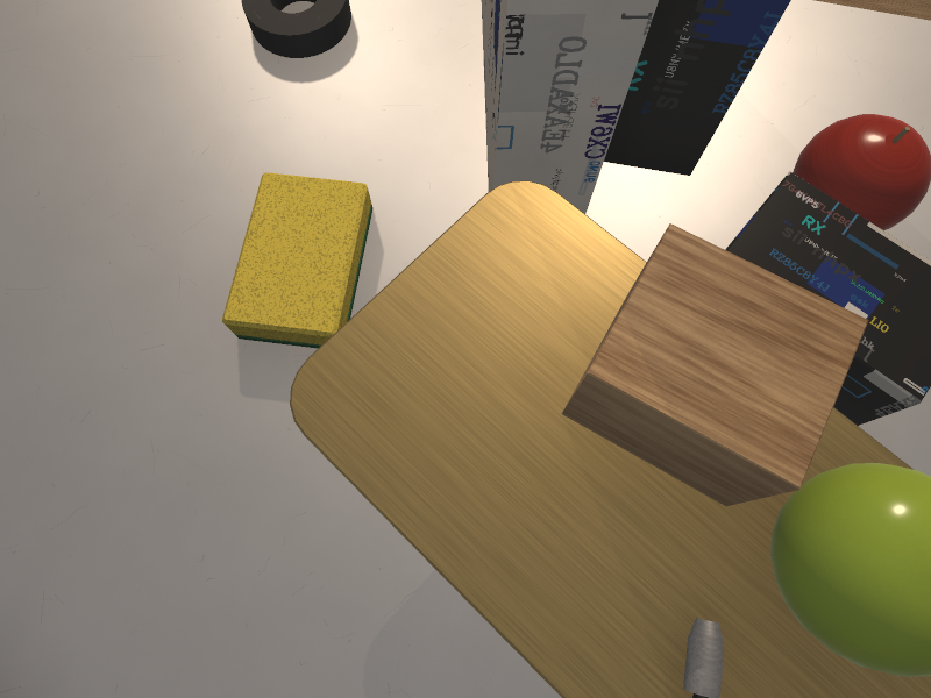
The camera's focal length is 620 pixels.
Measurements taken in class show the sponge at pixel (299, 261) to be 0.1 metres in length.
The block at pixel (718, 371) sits 0.21 metres from the camera.
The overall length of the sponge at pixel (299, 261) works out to 0.1 metres.
